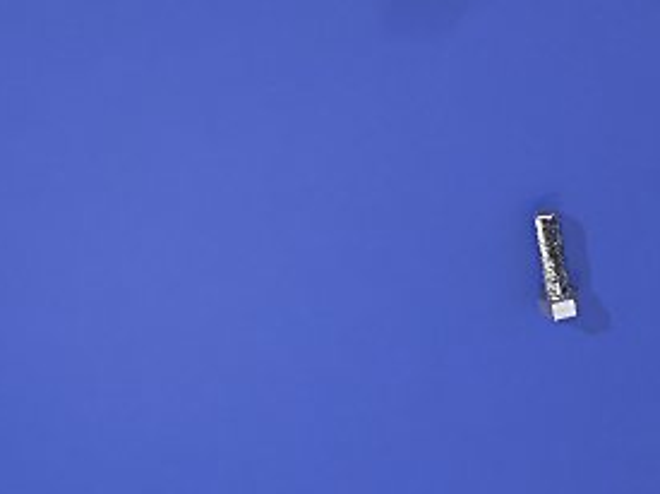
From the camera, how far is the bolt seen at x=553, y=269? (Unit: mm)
232 mm
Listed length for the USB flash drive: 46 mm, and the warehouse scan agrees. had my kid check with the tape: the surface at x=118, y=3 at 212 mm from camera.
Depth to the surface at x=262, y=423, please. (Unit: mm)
263 mm
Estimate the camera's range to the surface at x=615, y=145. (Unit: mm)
232 mm
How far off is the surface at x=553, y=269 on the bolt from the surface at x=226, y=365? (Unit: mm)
93 mm
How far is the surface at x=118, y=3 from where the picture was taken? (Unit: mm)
212 mm
